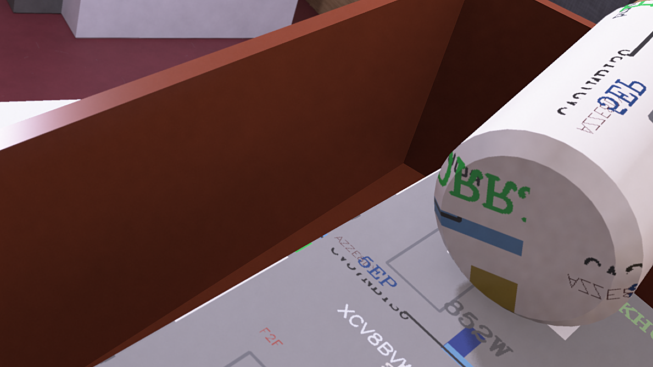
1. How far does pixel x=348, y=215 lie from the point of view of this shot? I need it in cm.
~48.4 cm.
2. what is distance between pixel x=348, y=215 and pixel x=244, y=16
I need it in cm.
~185.9 cm.
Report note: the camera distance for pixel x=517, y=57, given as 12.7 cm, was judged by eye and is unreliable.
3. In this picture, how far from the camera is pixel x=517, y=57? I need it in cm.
~47.9 cm.
